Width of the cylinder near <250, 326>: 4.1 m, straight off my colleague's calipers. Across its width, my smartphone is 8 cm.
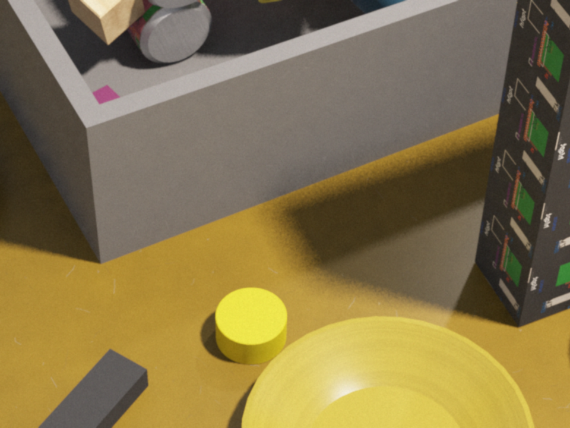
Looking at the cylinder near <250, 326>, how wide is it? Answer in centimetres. It looks closer to 4.1 cm, so I'd double-check that 4.1 m.
